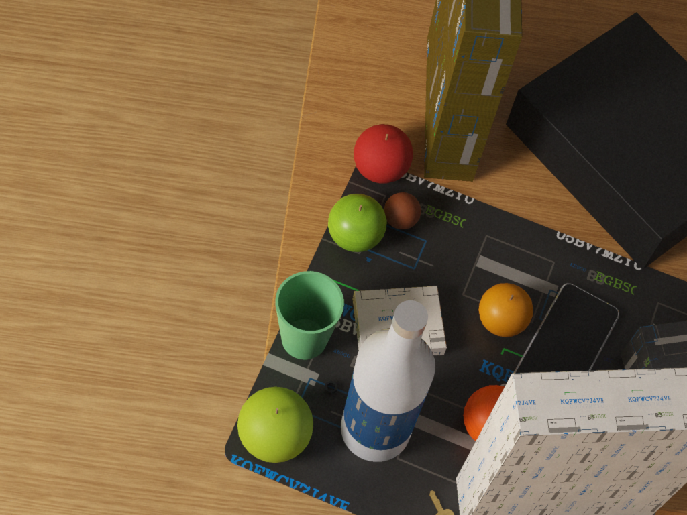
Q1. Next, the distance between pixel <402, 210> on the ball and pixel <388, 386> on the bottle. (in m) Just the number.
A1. 0.32

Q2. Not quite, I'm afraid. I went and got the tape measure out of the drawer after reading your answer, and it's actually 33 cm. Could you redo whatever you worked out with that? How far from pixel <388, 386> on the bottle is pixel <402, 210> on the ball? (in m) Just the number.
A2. 0.33

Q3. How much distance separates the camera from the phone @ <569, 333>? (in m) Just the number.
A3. 1.55

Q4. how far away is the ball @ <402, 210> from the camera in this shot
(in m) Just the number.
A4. 1.57

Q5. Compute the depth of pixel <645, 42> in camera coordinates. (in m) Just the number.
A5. 1.66

